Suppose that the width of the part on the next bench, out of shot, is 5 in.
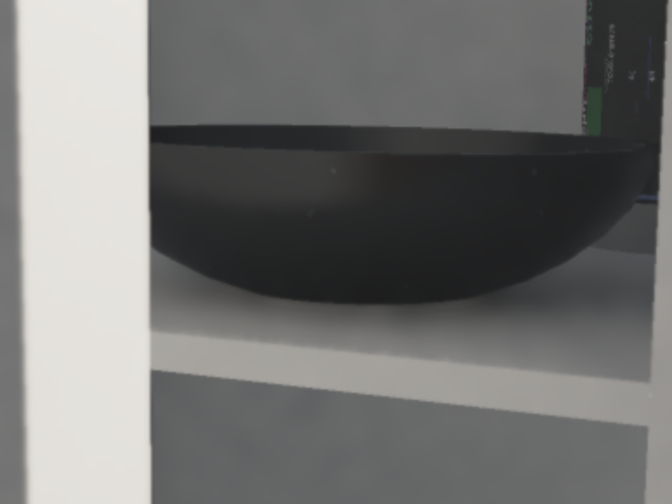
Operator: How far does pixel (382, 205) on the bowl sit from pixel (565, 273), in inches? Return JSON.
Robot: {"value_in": 4.4}
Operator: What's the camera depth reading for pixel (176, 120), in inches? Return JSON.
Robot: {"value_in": 25.7}
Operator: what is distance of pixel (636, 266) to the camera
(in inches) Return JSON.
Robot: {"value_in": 16.4}
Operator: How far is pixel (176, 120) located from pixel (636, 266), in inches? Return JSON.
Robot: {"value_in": 11.3}
